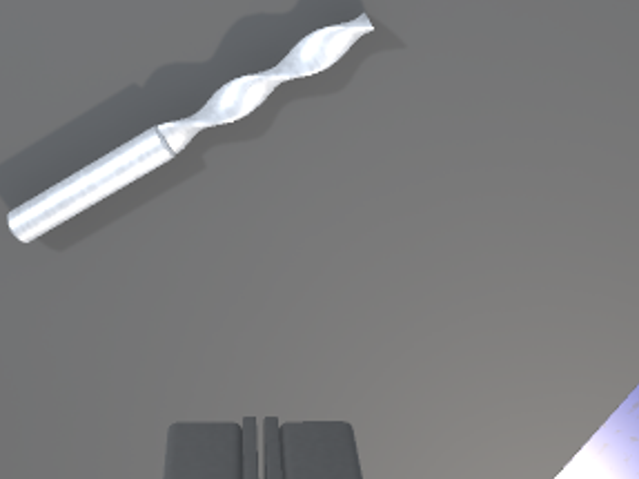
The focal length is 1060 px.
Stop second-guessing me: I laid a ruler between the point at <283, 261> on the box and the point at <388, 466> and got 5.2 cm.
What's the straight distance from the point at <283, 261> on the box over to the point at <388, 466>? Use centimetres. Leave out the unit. 5.2
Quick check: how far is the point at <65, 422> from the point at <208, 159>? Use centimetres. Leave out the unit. 6.3
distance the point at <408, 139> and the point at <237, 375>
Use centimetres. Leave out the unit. 5.7
